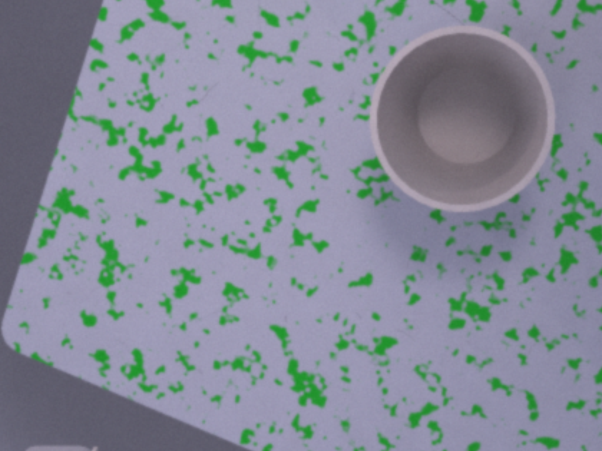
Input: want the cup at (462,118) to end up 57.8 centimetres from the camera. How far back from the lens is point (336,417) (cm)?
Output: 51.5 centimetres
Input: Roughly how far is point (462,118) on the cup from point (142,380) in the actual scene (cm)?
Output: 22.3 centimetres
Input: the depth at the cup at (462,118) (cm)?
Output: 47.6 centimetres
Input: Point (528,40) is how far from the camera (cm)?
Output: 46.9 centimetres
